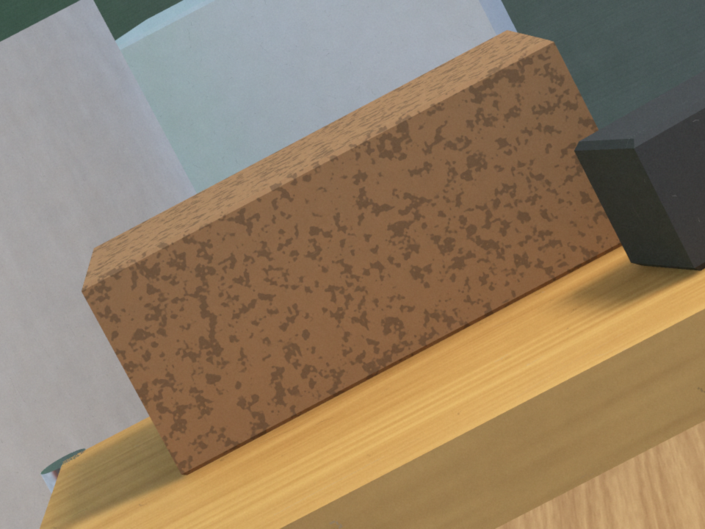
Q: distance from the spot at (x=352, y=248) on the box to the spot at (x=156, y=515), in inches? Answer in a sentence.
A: In the real scene, the spot at (x=352, y=248) on the box and the spot at (x=156, y=515) are separated by 2.4 inches, point to point.
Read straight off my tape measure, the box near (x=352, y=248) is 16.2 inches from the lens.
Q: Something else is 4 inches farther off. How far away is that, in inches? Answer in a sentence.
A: That would be 20.2 inches.
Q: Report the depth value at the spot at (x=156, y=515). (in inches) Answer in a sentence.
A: The distance from the camera to the spot at (x=156, y=515) is 15.7 inches.
